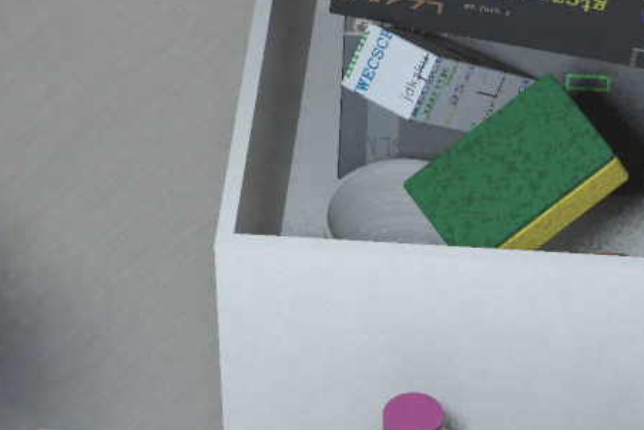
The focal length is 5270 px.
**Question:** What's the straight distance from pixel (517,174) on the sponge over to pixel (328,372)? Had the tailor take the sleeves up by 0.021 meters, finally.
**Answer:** They're about 0.14 meters apart.

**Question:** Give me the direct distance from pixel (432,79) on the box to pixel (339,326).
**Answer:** Straight line: 0.15 meters.

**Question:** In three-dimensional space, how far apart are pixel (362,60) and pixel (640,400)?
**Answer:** The distance is about 0.23 meters.

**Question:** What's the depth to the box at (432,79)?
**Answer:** I'd estimate 2.67 meters.

